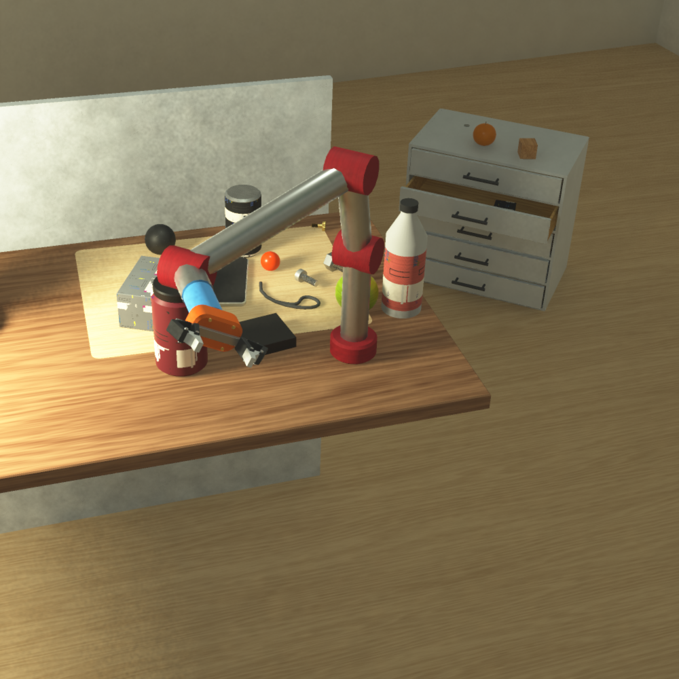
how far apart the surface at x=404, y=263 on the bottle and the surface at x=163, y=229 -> 0.47m
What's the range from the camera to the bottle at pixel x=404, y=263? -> 1.86m
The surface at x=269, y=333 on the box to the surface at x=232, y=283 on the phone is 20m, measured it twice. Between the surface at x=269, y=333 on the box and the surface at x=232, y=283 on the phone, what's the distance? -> It looks closer to 0.19m, so I'd double-check that 20m.
